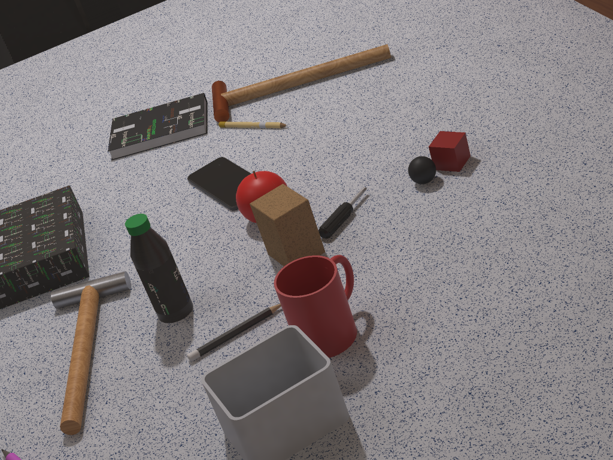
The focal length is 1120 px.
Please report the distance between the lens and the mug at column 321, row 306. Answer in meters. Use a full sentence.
Along the camera's viewing axis, the mug at column 321, row 306 is 1.309 meters out.
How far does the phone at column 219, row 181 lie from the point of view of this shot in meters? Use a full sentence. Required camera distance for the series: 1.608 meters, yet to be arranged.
The camera depth at the phone at column 219, row 181 is 1.743 meters.
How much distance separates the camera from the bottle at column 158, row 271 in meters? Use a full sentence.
The bottle at column 158, row 271 has a depth from the camera of 1.446 meters.
